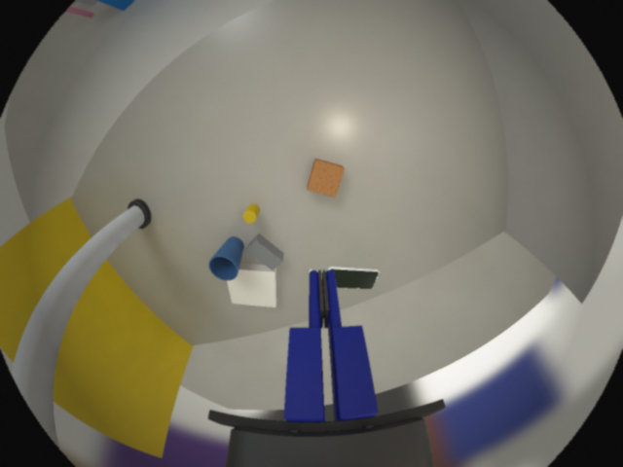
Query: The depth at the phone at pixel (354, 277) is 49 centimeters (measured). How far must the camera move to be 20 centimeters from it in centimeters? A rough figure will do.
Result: 29 centimeters.
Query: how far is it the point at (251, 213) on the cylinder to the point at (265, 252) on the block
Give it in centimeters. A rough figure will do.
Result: Approx. 9 centimeters.
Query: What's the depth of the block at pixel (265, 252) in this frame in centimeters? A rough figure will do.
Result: Approx. 41 centimeters.
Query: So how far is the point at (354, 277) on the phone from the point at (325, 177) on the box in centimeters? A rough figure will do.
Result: Approx. 26 centimeters.
